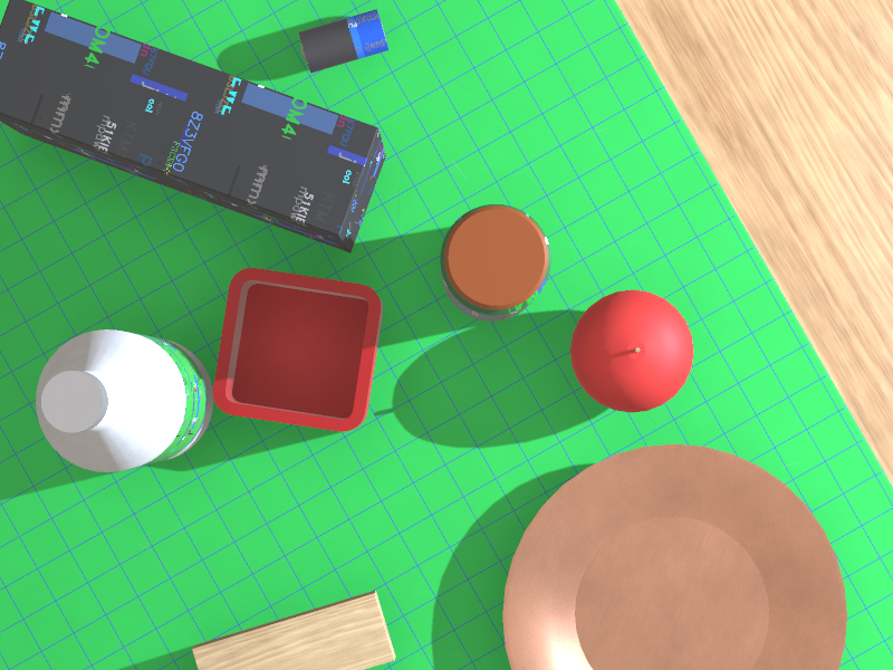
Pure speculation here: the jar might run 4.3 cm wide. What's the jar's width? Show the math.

Distance ≈ 128.6 cm
Edges: (453, 302), (533, 221)
Size in the image = √((533 - 453)² + (302 - 221)²) = 114 px
Focal length ≈ 2310 px
Real size = distance · size in the image / focal length = 128.6 · 114 / 2310 = 6.3 cm
